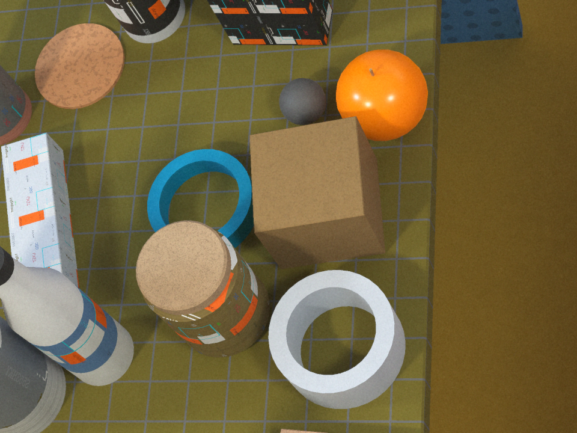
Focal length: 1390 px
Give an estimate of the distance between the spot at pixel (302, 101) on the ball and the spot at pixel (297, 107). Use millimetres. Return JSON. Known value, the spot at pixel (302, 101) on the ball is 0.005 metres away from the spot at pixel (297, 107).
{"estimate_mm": 5}
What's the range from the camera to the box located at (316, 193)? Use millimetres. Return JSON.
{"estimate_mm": 824}
